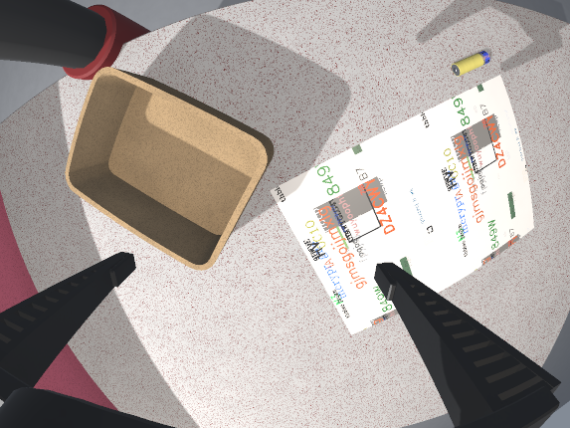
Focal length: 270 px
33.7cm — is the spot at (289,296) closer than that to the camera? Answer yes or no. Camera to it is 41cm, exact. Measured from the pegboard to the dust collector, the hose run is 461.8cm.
no

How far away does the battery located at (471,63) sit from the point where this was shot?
27.1cm

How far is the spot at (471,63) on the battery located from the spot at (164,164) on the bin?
45.6cm

